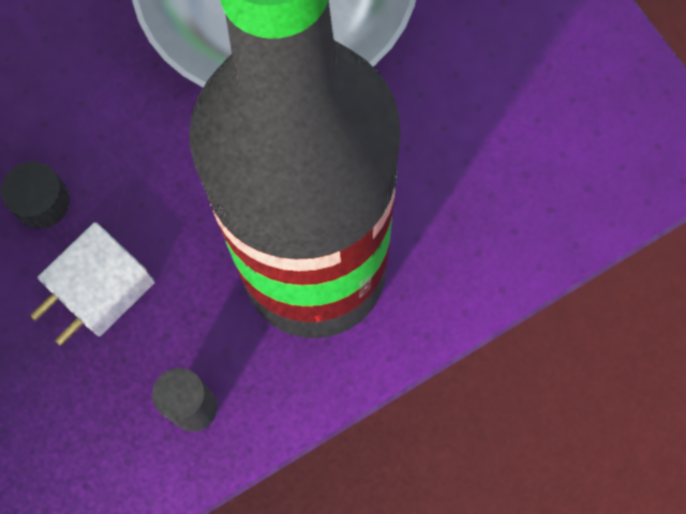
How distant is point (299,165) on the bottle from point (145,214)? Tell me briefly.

Around 24.2 cm.

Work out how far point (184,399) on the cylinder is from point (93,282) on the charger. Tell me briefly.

~8.5 cm

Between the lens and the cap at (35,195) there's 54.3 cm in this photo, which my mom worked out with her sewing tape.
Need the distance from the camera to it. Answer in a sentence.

I'll go with the given 54.3 cm.

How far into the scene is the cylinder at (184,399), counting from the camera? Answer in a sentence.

The depth is 48.4 cm.

